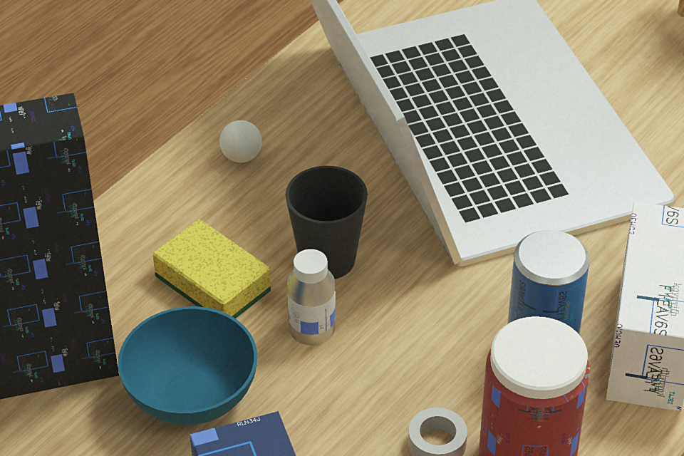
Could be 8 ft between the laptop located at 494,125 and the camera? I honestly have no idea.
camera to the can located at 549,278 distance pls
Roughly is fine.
5 ft.
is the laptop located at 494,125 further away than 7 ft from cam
No.
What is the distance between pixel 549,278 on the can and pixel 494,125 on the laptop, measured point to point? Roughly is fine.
1 ft.
